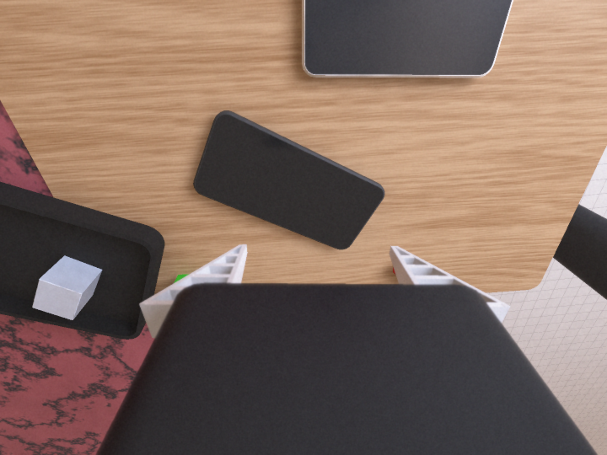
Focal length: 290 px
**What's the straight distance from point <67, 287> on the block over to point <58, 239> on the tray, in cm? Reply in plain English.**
The direct distance between point <67, 287> on the block and point <58, 239> on the tray works out to 4.9 centimeters.

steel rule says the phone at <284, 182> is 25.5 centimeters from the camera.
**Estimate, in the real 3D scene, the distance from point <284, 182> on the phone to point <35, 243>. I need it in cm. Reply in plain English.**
Between point <284, 182> on the phone and point <35, 243>, the distance is 24.7 centimeters.

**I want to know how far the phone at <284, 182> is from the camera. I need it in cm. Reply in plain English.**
In camera coordinates, the phone at <284, 182> has a depth of 25.5 centimeters.

